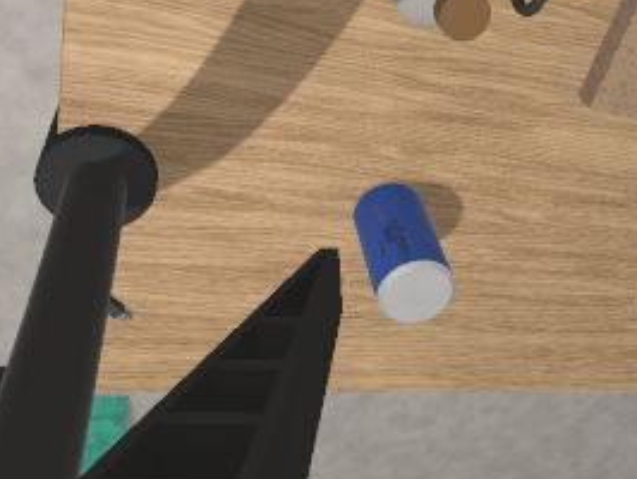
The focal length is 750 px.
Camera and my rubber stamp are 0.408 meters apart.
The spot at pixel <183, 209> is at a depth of 0.676 meters.
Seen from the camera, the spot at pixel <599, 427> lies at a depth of 2.253 meters.
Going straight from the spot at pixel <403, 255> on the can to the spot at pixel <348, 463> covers 1.672 meters.
